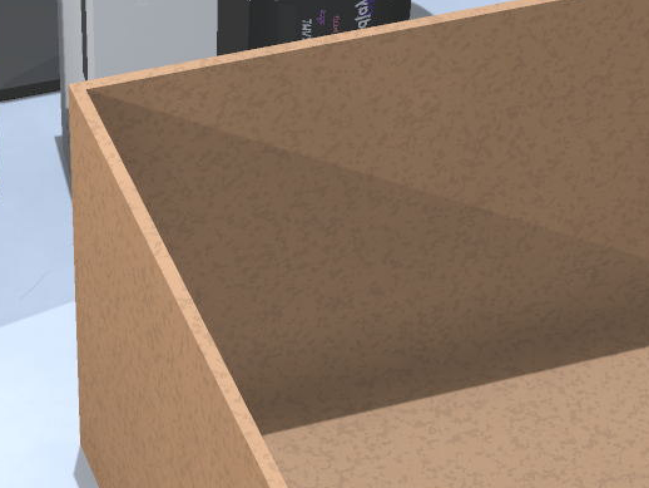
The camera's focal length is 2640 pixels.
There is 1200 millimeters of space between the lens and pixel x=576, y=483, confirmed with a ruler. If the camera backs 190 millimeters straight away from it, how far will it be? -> 1390 millimeters
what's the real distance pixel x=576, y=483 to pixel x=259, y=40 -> roughly 310 millimeters
